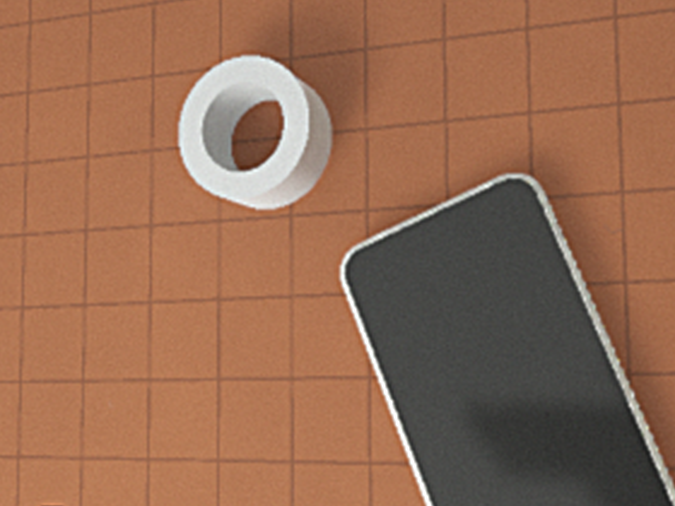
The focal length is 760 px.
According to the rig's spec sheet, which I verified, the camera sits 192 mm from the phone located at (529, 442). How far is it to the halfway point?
96 mm
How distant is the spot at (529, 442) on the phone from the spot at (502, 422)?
9 mm
